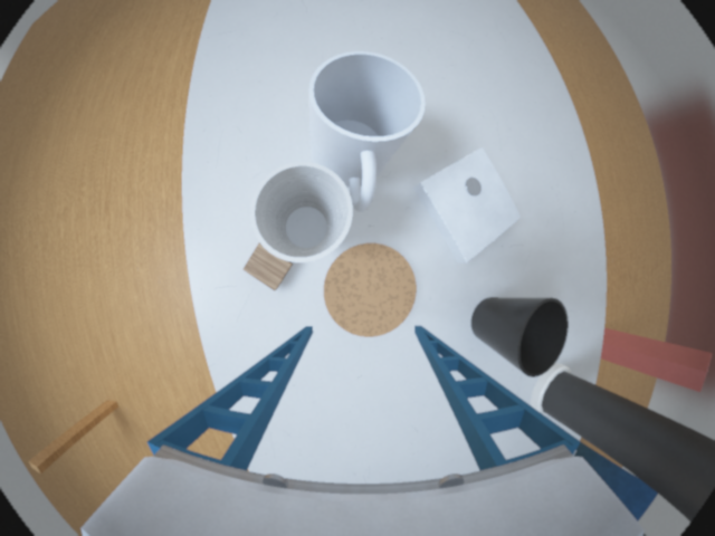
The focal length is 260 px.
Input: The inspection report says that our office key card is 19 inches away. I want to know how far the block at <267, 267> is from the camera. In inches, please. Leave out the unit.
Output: 9.3
